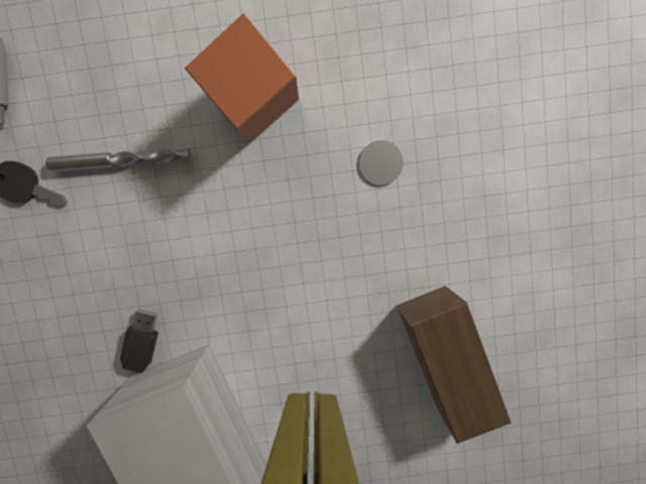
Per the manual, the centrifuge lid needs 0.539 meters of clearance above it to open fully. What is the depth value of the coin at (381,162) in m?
0.236 meters
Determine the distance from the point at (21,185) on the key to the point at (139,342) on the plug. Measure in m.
0.113 meters
